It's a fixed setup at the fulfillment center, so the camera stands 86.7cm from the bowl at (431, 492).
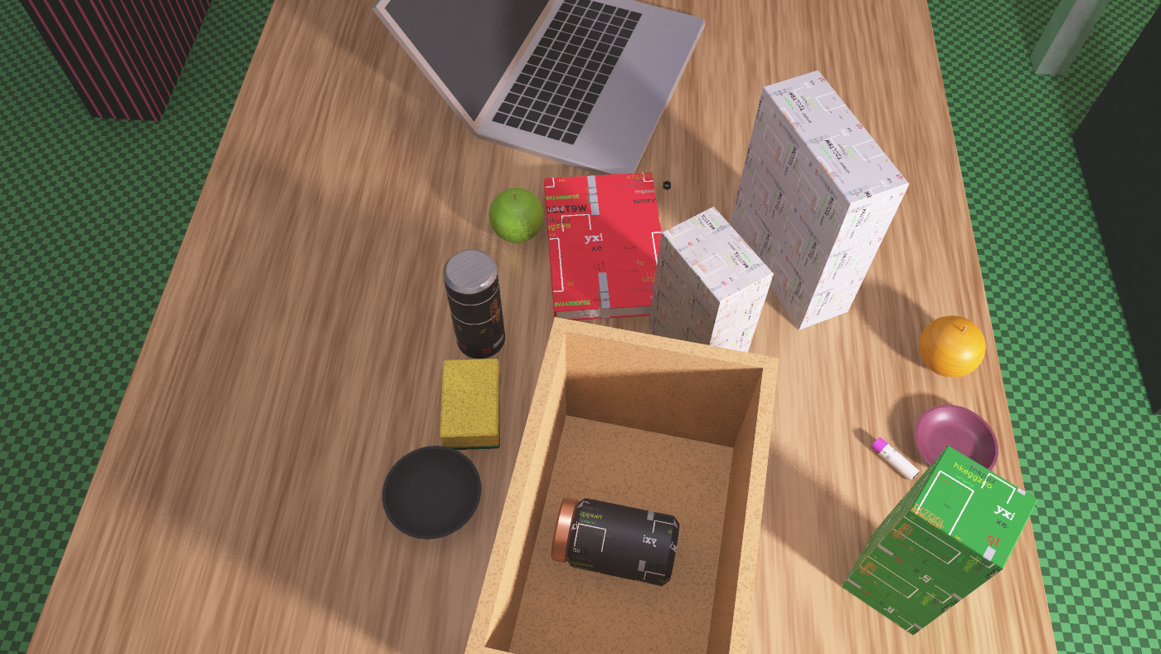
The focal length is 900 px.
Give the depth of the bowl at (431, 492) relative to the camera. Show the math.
Depth = 86.7 cm (your figure)
There's nothing to calculate: the depth is 86.7 cm.
